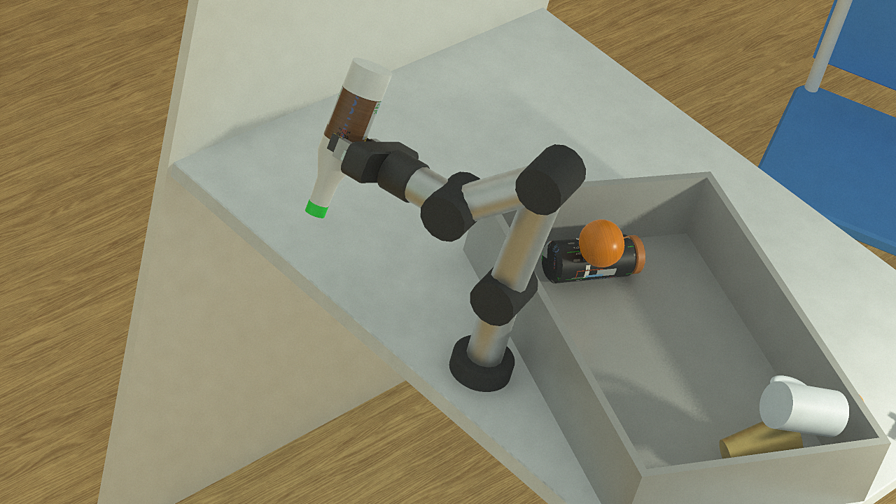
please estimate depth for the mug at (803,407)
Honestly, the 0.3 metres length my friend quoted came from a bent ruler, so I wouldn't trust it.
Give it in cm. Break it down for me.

Physical size ≈ 12.9 cm
Edges: (760, 399), (848, 412)
Apparent size = √((848 - 760)² + (412 - 399)²) = 89 px
Focal length ≈ 2480 px
Depth = focal length · physical size / apparent size = 2480 · 12.9 / 89 = 359.5 cm
